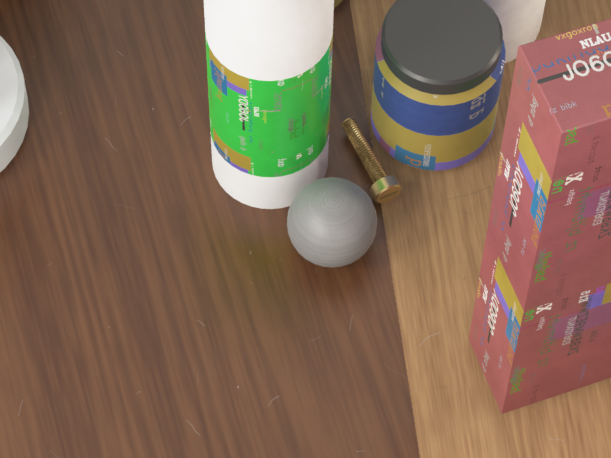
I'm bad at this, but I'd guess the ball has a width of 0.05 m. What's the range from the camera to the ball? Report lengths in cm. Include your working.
True span ≈ 5.6 cm
Edges: (291, 242), (371, 202)
Span in pixels = √((371 - 291)² + (242 - 202)²) = 89 px
Focal length ≈ 2160 px
Depth = focal length · true span / span in pixels = 2160 · 5.6 / 89 = 135.9 cm
